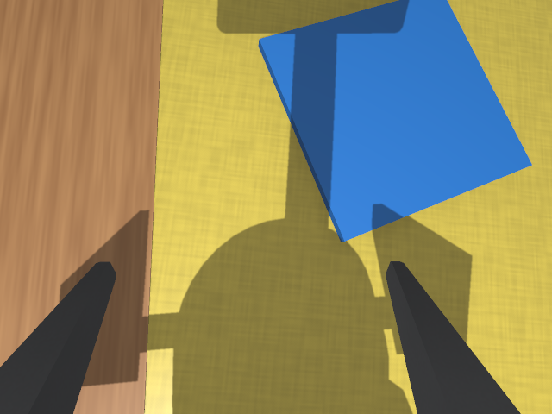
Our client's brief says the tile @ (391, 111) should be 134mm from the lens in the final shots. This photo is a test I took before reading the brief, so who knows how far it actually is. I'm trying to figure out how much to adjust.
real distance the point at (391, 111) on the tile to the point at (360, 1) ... 64mm
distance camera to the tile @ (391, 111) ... 162mm
